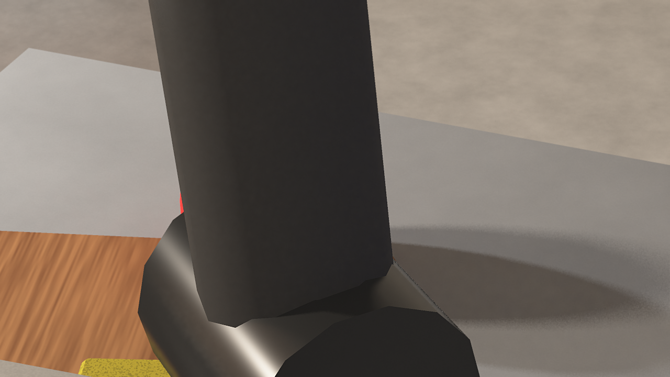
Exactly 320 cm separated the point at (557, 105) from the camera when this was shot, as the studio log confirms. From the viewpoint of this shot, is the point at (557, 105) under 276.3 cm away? No
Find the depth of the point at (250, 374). Approximately 82.4 cm
